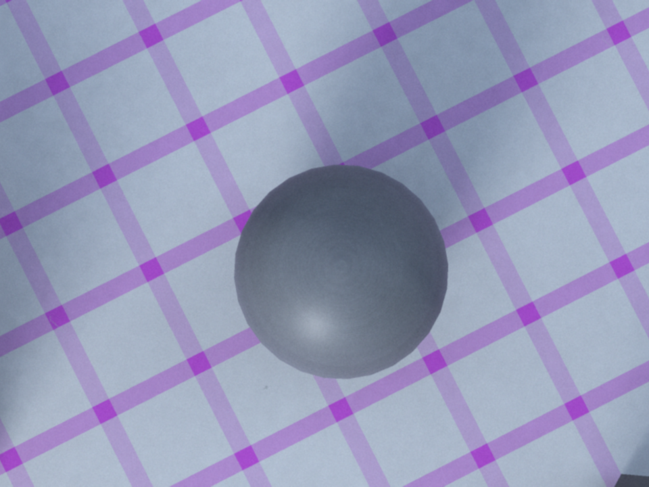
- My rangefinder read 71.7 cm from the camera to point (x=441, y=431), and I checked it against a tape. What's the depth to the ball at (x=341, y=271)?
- ~66.9 cm
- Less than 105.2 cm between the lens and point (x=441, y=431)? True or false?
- True
